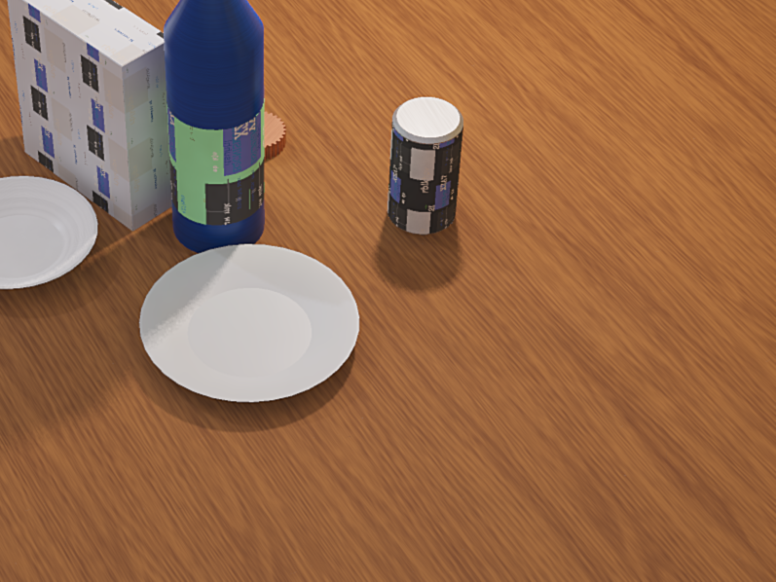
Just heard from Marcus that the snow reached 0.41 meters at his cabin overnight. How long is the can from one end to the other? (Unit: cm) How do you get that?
Depth ≈ 179.8 cm
Endpoints: (421, 234), (429, 97)
Size in the image = √((429 - 421)² + (234 - 97)²) = 137 px
Focal length ≈ 1910 px
Real size = depth · size in the image / focal length = 179.8 · 137 / 1910 = 12.9 cm
